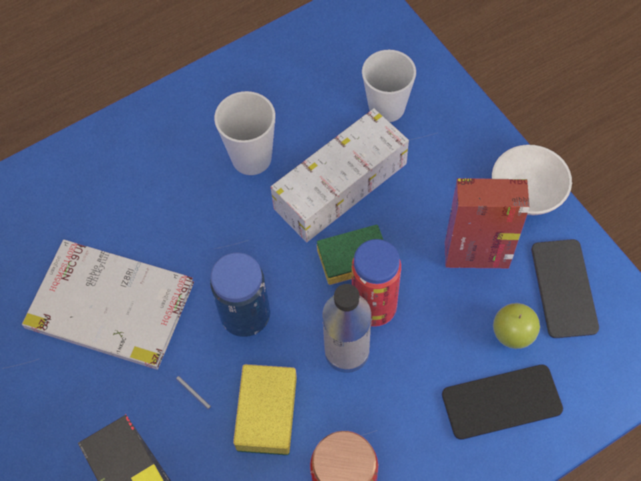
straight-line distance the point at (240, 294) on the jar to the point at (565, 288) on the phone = 0.5 meters
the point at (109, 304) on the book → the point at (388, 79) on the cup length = 0.5 meters
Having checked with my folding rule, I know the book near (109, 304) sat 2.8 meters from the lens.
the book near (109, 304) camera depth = 2.8 meters
